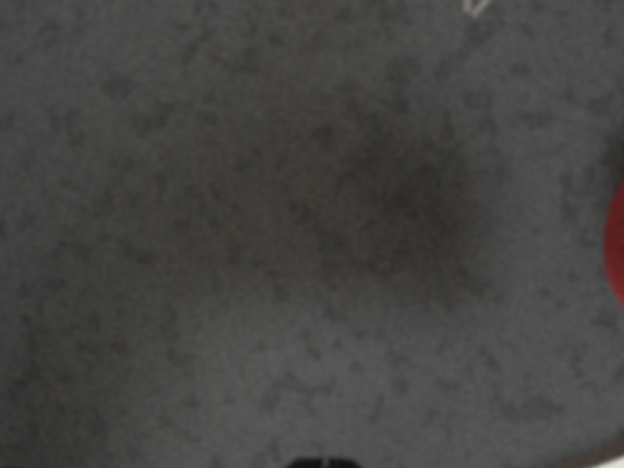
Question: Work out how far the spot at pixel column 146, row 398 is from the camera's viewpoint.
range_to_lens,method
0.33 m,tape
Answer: 0.33 m

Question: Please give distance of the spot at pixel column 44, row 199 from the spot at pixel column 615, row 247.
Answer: about 0.299 m

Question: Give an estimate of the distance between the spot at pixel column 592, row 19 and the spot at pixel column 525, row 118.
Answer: about 0.063 m

